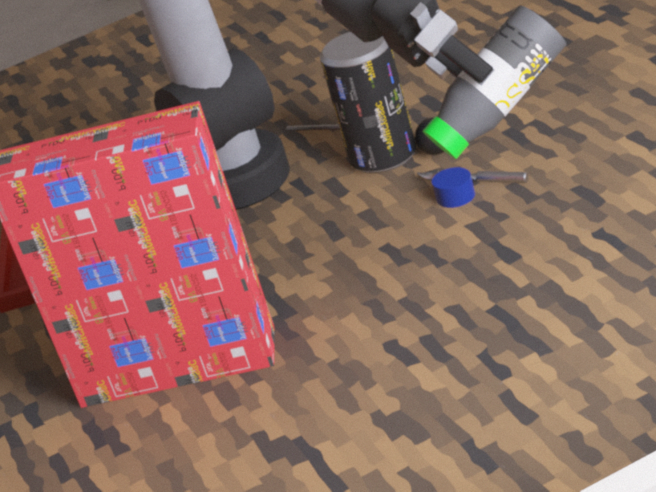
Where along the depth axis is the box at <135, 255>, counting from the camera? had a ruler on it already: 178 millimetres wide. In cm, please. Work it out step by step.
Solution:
True size ≈ 17.8 cm (your figure)
Endpoints: (32, 293), (239, 224)
Size in pixels = √((239 - 32)² + (293 - 224)²) = 218 px
Focal length ≈ 1500 px
Distance = focal length × true size / size in pixels = 1500 × 17.8 / 218 = 122.5 cm
